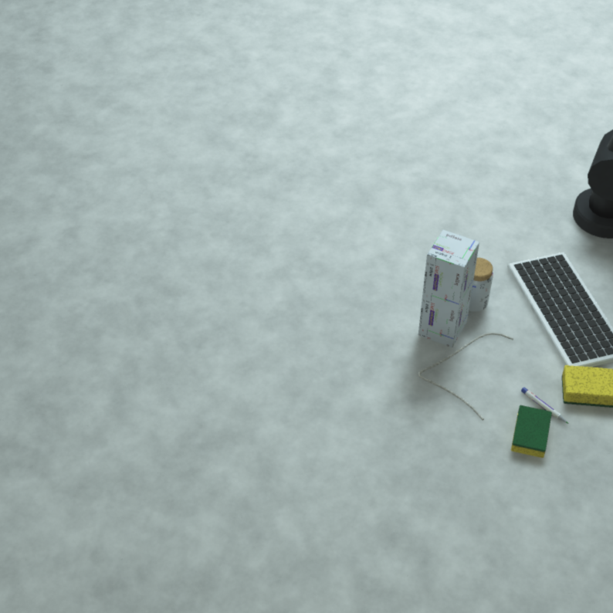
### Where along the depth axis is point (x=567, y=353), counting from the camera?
Approximately 2.1 meters

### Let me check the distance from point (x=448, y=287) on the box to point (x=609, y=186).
Approximately 0.5 meters

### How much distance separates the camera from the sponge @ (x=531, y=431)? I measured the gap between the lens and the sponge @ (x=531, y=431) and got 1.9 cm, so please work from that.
Roughly 1.9 meters. The 1.9 cm figure must have the wrong number or unit.

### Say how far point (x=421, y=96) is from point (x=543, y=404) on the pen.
Approximately 1 meter

